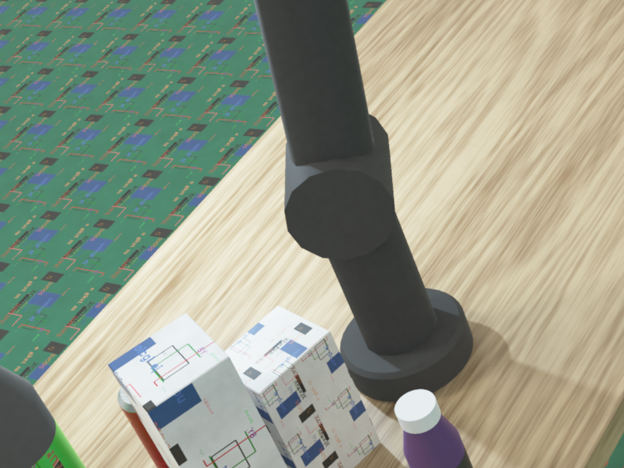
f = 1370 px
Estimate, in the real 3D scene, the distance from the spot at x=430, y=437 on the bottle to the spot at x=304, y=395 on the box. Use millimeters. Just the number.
136

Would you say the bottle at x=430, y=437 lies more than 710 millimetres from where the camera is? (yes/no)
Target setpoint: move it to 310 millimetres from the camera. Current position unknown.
Yes.

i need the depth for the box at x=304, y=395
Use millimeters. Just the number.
1058

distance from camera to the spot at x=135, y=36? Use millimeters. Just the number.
3435

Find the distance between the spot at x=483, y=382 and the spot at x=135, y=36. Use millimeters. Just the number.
2445

